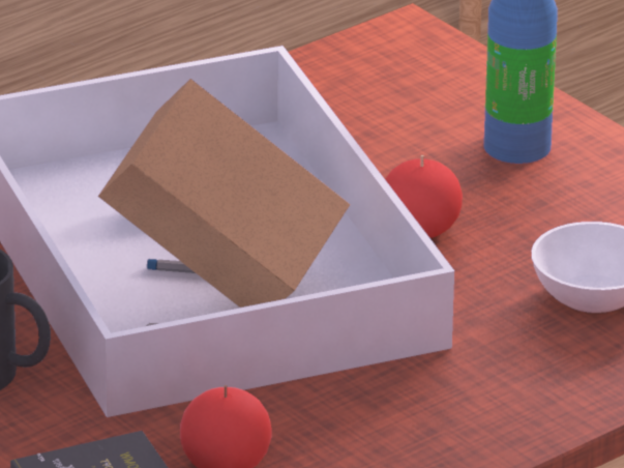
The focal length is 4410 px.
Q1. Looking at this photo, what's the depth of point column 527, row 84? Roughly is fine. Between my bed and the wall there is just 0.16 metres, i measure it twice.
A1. Approx. 3.9 metres.

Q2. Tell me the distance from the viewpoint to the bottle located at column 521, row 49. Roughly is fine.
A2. Approx. 3.8 metres.

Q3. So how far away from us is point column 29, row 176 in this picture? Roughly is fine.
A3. Approx. 3.9 metres.

